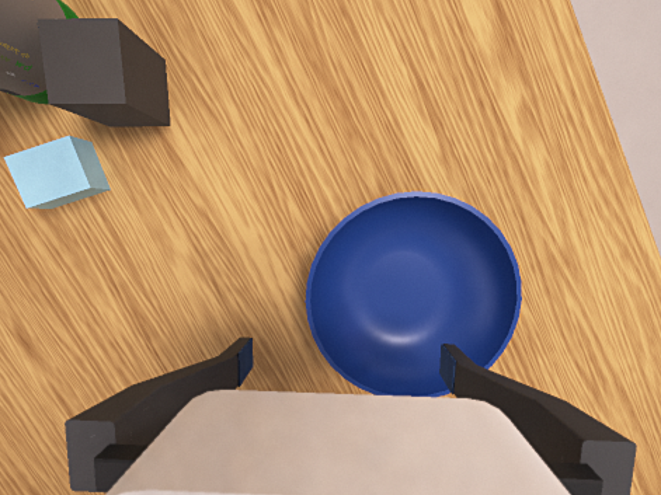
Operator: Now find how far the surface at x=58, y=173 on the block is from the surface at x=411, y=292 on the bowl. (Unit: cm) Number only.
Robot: 25
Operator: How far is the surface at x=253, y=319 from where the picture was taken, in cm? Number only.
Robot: 22.3
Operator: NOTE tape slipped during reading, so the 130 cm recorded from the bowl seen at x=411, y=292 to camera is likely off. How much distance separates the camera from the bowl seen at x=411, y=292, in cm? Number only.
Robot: 21.1
